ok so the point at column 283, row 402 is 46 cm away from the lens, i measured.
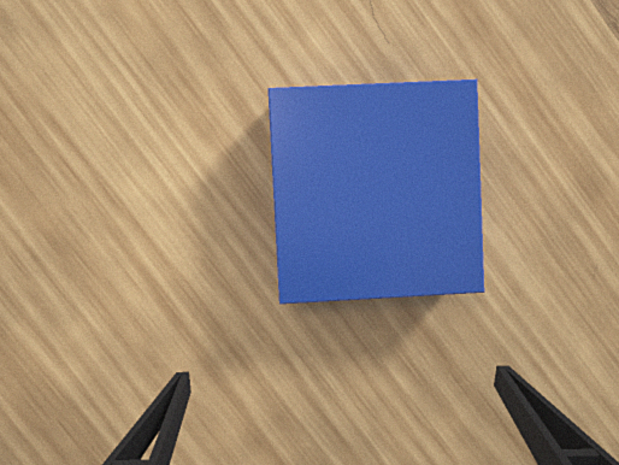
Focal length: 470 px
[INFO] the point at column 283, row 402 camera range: 46 cm
